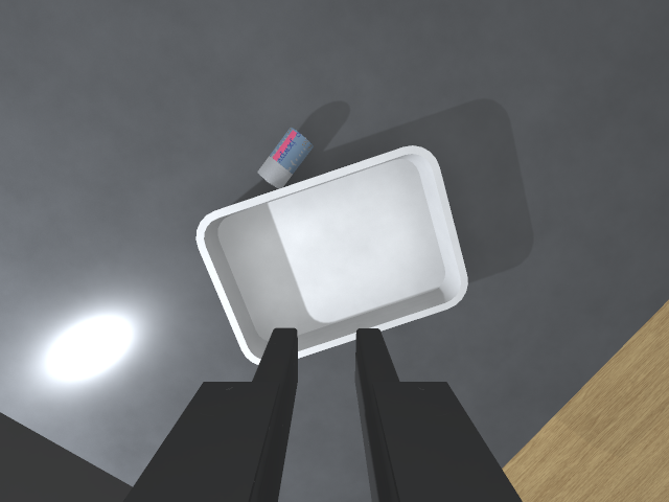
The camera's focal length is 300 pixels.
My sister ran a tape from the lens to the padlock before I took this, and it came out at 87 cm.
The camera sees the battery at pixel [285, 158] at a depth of 26 cm.
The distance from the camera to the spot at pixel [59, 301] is 30 cm.
